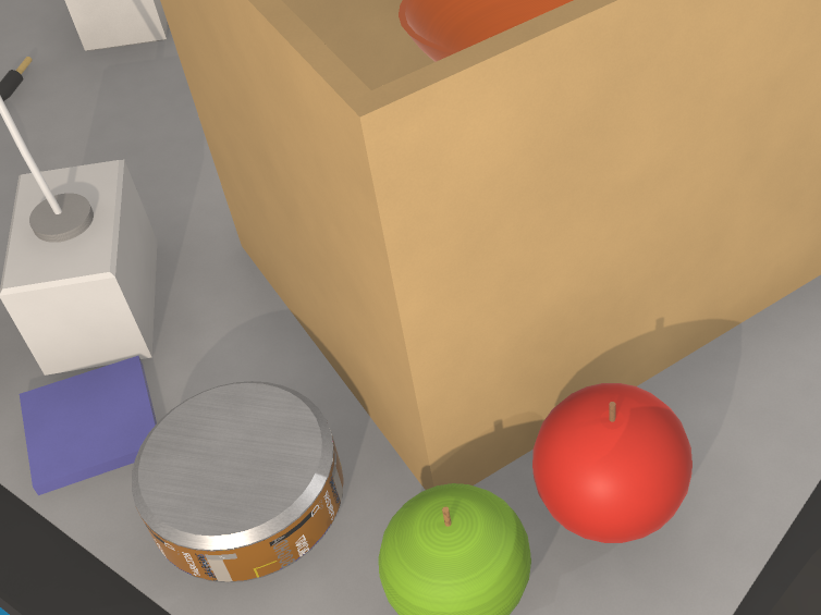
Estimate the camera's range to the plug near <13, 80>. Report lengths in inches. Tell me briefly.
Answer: 28.5 in, roughly.
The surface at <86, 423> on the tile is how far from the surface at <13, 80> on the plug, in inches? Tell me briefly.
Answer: Estimated: 11.2 in.
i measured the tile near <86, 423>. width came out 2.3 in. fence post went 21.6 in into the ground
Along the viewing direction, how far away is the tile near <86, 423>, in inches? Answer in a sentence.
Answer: It's 21.9 in away.
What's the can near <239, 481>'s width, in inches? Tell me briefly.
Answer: 3.3 in wide.
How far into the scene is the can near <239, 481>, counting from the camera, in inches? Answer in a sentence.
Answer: The camera is 19.6 in from the can near <239, 481>.
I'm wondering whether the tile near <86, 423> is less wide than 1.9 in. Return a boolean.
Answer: false
